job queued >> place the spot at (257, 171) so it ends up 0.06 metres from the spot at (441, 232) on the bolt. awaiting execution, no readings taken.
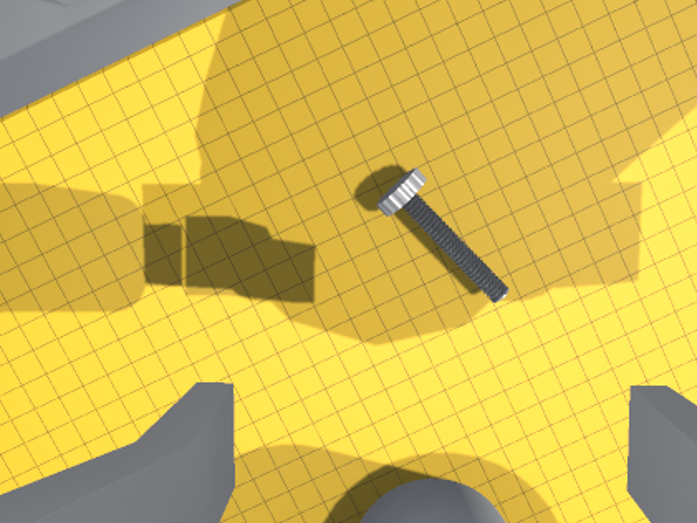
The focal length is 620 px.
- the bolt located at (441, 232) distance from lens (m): 0.22
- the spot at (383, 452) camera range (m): 0.25
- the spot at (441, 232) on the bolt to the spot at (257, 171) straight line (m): 0.07
